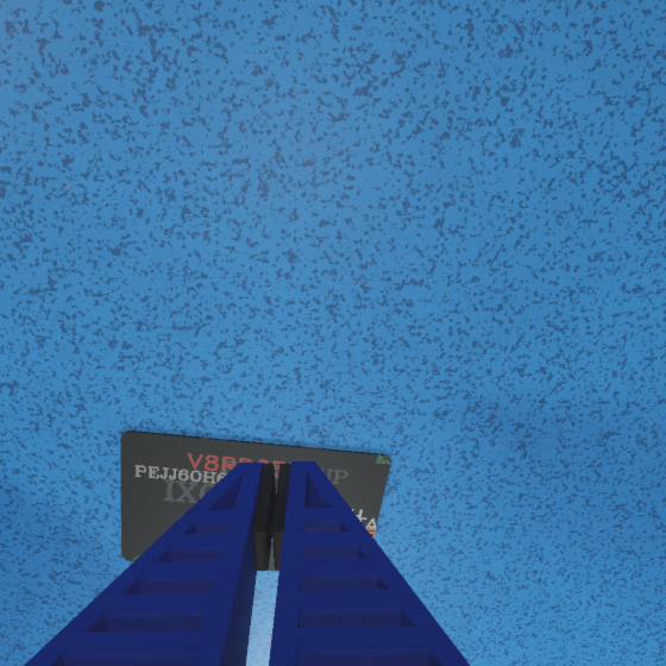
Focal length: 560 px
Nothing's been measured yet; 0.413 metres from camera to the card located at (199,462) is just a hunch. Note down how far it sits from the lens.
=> Around 0.179 metres.
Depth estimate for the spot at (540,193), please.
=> Around 0.15 metres.
